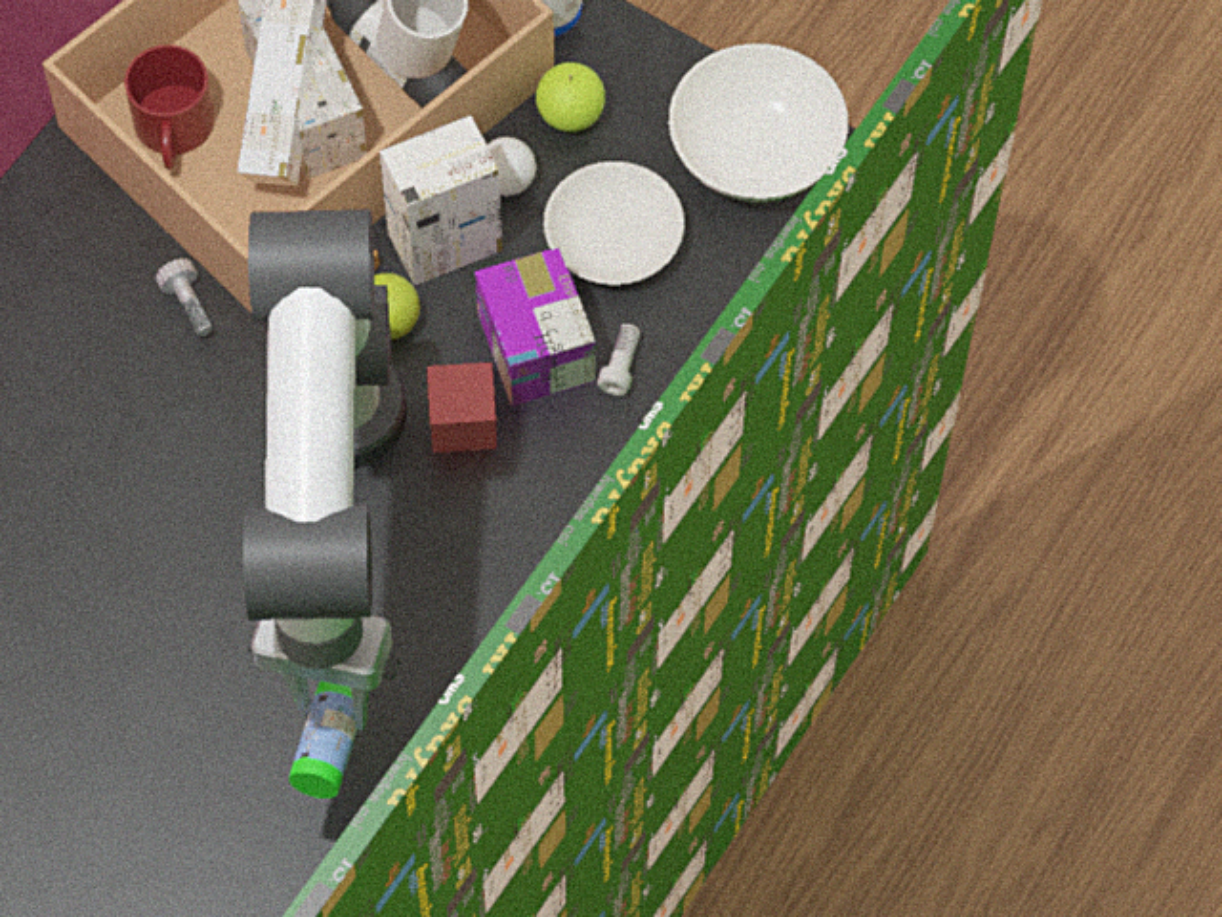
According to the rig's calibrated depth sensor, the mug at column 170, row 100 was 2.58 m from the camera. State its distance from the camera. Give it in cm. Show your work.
Distance = 258.0 cm, as given
Answer: 258.0 cm
